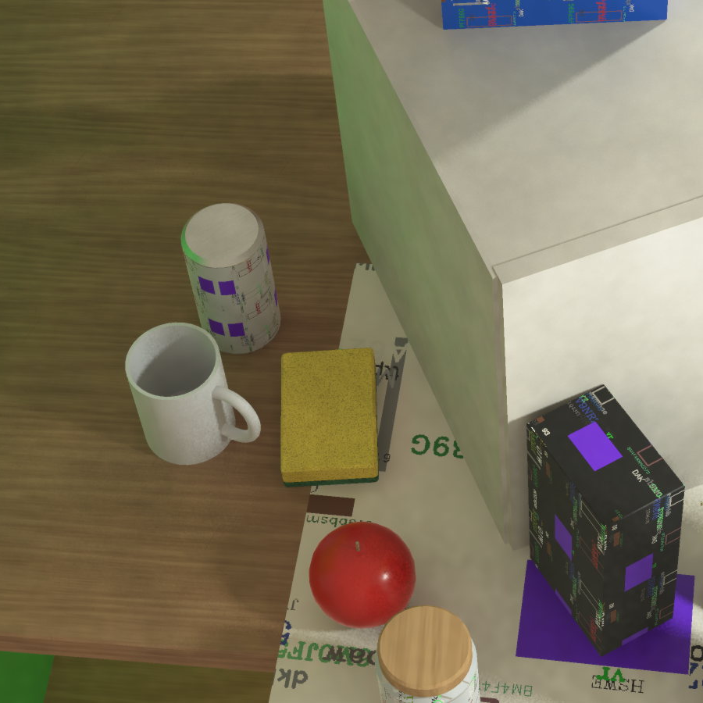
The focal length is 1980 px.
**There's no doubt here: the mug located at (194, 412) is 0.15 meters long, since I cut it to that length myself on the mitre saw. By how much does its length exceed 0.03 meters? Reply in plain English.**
Going by the figure you gave, it's 0.12 meters.

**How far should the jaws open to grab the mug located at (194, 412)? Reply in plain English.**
The true width of the mug located at (194, 412) is 0.1 meters.

